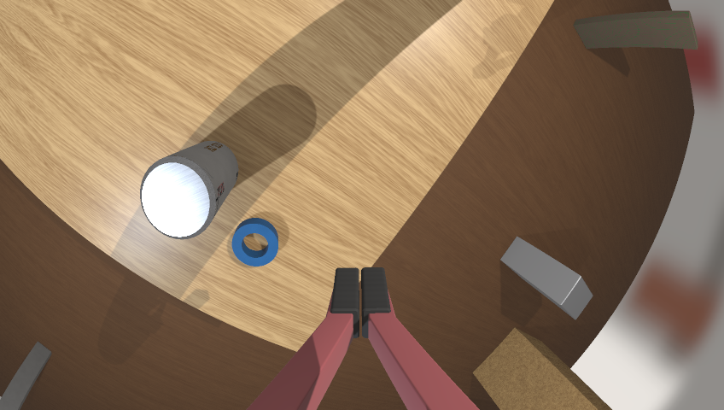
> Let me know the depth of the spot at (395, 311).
approx. 142.6 cm
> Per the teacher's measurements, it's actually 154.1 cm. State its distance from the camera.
154.1 cm
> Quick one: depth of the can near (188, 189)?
approx. 19.6 cm
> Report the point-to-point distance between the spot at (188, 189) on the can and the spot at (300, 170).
approx. 16.6 cm
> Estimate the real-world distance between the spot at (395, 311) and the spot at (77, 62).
approx. 165.2 cm
